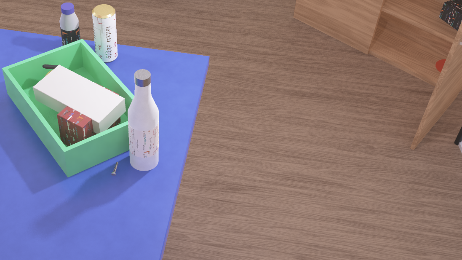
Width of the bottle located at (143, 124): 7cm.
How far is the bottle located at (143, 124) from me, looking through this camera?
Roughly 153cm.
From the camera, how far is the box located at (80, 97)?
Roughly 167cm.
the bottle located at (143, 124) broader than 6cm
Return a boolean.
True
